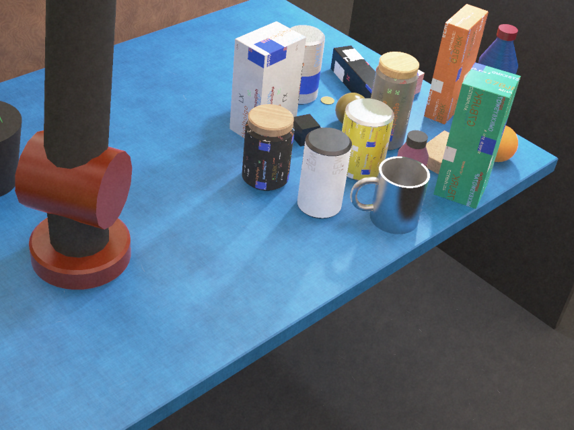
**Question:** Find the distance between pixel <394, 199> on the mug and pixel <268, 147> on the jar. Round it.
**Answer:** The straight-line distance between pixel <394, 199> on the mug and pixel <268, 147> on the jar is 20 centimeters.

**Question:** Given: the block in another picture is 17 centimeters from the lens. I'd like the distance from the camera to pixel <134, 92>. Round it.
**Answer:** The range from the camera to pixel <134, 92> is 149 centimeters.

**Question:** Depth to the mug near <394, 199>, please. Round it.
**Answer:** In camera coordinates, the mug near <394, 199> has a depth of 123 centimeters.

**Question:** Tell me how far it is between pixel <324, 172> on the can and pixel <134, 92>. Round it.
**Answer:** Measured in 3D, the distance from pixel <324, 172> on the can to pixel <134, 92> is 44 centimeters.

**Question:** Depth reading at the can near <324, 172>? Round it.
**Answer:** The can near <324, 172> is at a depth of 122 centimeters.

